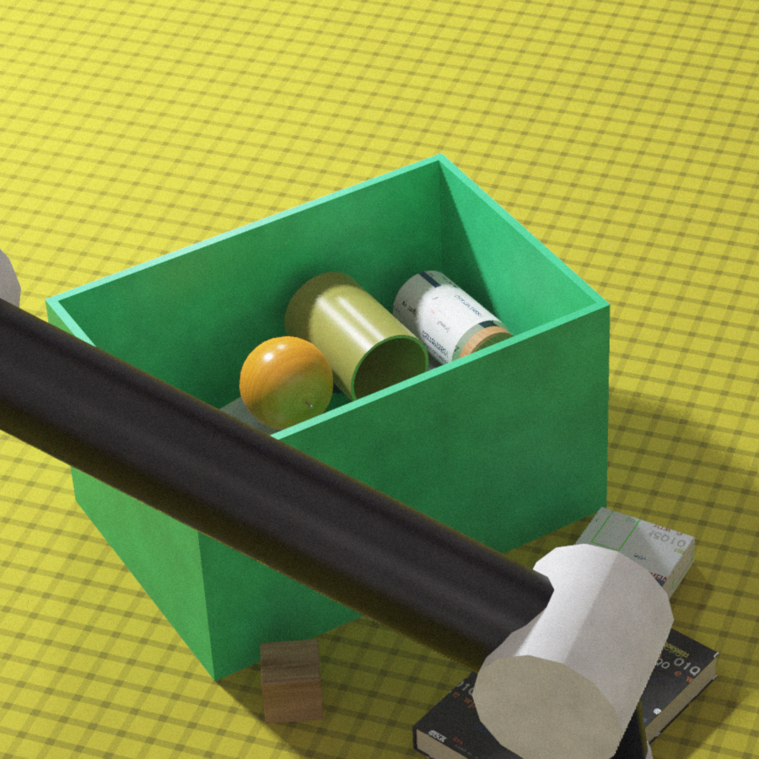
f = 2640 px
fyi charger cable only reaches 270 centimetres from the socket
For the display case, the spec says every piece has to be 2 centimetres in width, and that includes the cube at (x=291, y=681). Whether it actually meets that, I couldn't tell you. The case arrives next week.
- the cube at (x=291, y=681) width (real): 5 centimetres
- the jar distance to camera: 225 centimetres
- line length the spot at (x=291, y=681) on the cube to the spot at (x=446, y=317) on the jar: 37 centimetres
